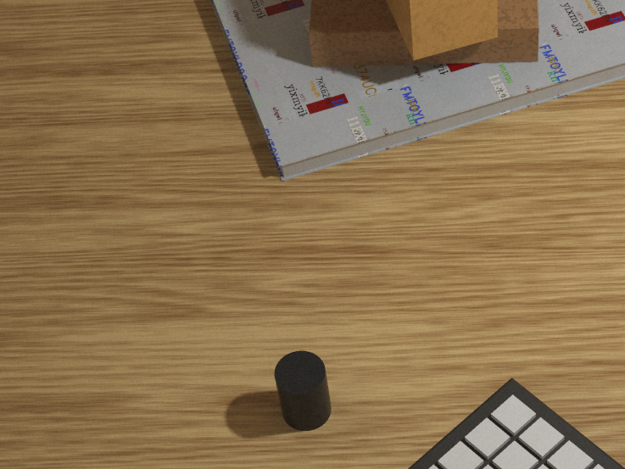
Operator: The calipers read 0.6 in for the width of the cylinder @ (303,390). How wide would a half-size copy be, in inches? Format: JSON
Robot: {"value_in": 0.3}
